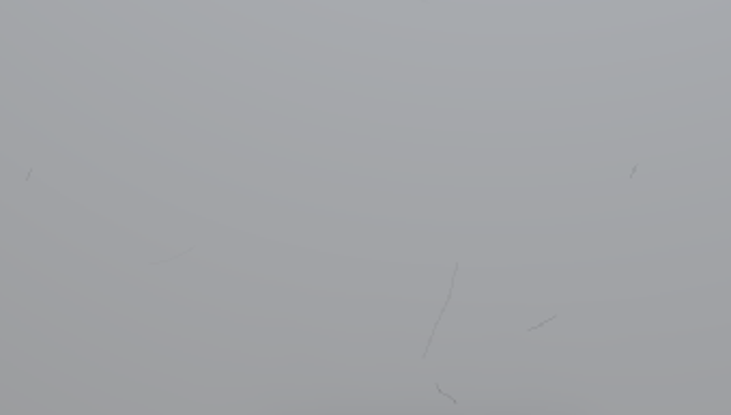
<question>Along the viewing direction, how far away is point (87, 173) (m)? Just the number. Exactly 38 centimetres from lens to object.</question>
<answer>0.38</answer>
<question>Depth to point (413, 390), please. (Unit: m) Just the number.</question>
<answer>0.357</answer>
